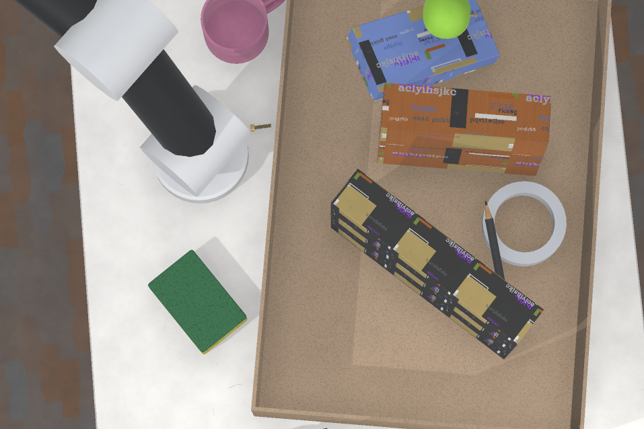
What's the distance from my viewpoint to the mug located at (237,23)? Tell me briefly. Looks like 9.6 feet.
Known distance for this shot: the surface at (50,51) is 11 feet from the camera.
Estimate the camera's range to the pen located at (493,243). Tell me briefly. 8.7 feet.
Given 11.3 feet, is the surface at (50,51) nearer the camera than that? yes
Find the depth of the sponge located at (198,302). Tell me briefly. Depth: 8.7 feet.
